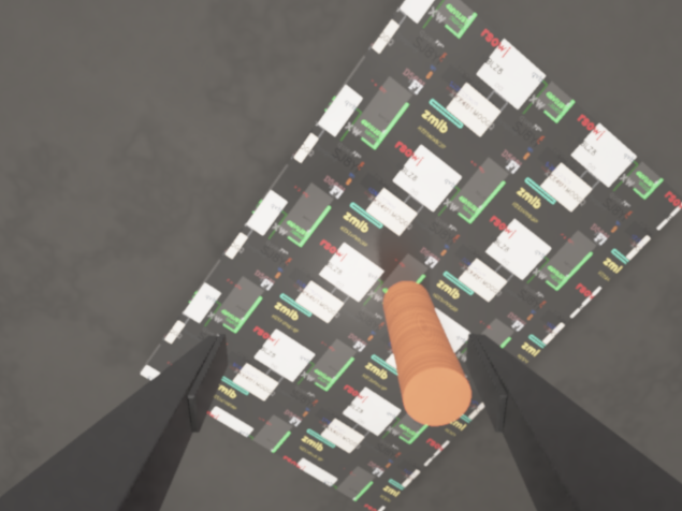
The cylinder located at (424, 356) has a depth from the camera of 177 mm.
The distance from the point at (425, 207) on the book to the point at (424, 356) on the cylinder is 84 mm.
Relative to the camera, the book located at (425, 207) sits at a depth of 234 mm.
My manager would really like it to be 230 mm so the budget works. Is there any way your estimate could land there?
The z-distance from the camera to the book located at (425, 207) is 234 mm.
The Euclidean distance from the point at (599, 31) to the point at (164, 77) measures 202 mm.
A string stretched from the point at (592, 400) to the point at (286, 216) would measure 209 mm.
